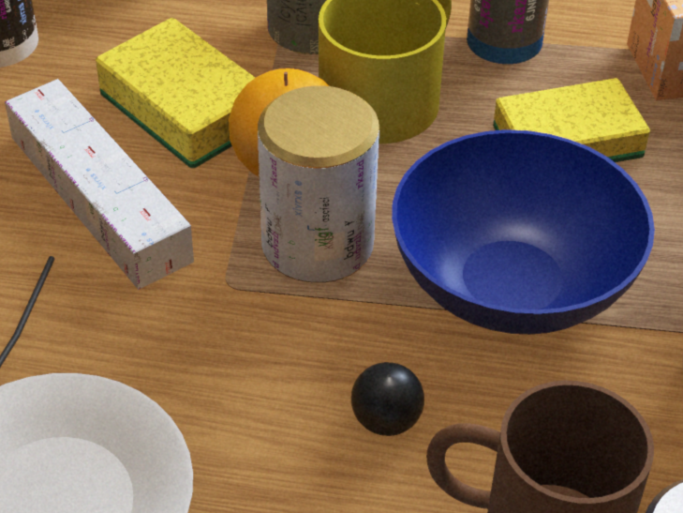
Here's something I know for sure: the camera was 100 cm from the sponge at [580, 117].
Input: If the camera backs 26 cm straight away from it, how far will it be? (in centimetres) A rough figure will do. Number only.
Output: 126
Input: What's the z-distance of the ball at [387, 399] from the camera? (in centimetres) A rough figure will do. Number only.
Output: 82
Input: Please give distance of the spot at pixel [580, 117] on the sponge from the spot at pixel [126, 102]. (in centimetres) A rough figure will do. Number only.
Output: 32
